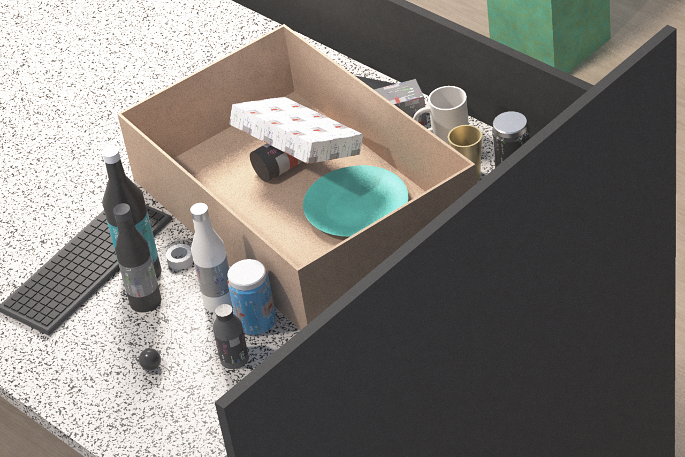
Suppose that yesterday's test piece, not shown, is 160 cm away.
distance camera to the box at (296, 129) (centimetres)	359
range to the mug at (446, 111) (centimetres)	369
